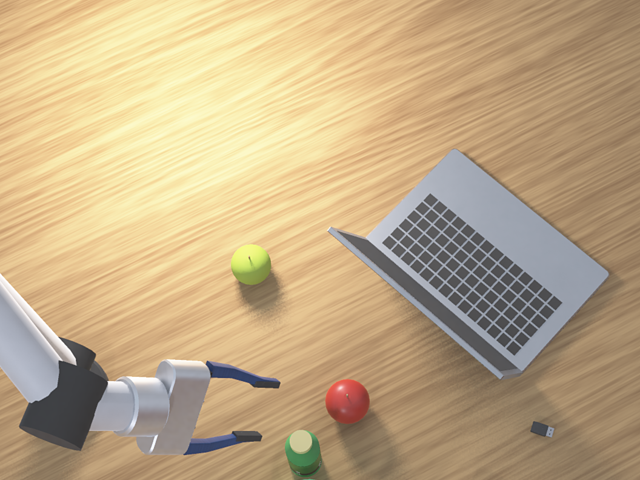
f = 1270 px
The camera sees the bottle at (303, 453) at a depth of 1.72 metres.
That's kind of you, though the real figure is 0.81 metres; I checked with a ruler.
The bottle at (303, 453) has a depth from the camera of 0.81 metres.
